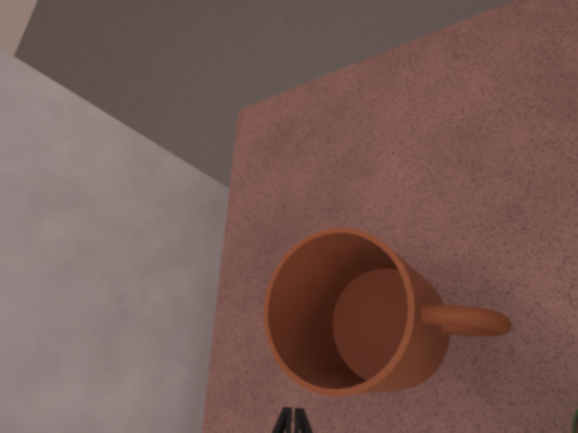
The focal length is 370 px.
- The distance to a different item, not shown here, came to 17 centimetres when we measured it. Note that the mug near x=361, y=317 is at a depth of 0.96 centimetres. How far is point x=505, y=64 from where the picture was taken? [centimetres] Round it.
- 28 centimetres
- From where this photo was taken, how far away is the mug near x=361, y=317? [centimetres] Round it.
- About 27 centimetres, going by the photo. Is 0.96 centimetres a typo?
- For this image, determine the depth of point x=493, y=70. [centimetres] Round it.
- 29 centimetres
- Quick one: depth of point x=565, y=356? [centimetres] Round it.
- 21 centimetres
